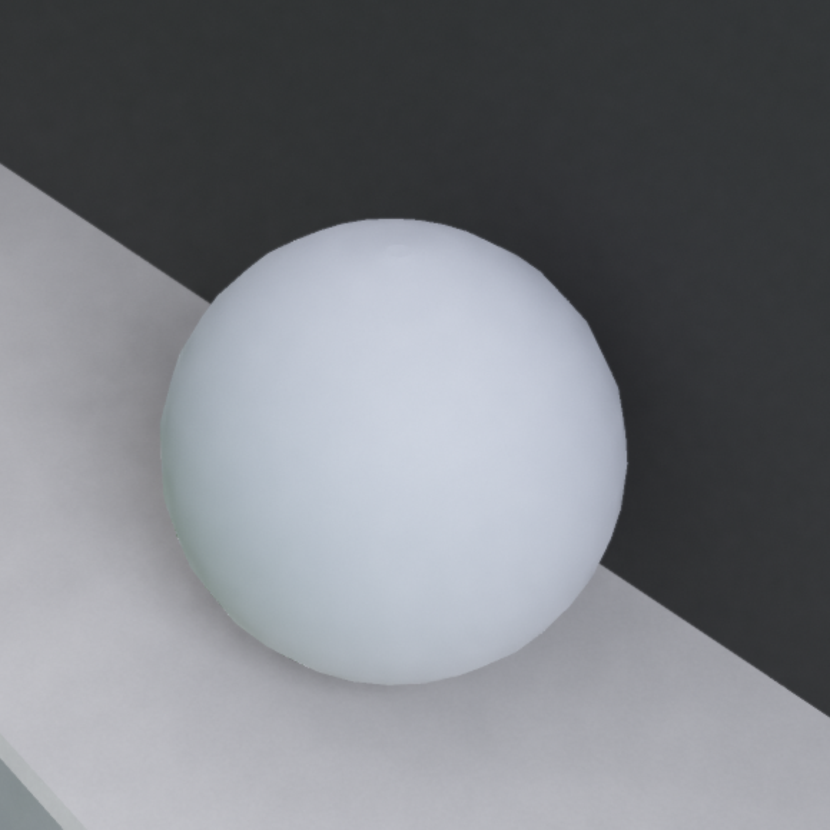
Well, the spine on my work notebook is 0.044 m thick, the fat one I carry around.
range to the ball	0.25 m
